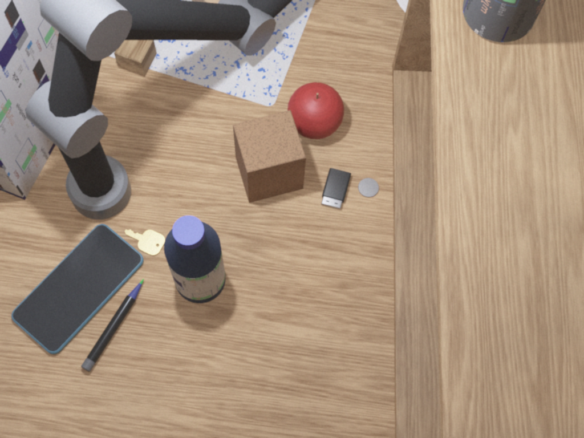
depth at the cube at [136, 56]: 106 cm
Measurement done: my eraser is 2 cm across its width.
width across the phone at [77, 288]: 7 cm
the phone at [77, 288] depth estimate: 99 cm
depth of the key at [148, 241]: 101 cm
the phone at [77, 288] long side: 14 cm
